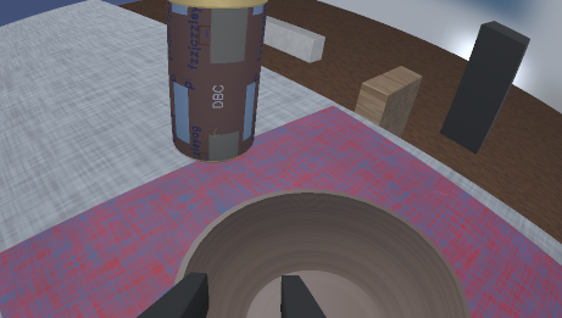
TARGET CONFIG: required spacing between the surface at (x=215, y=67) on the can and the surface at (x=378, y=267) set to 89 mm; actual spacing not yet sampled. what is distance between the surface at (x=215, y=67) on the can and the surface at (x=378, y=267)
roughly 153 mm
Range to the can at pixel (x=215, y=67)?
roughly 208 mm
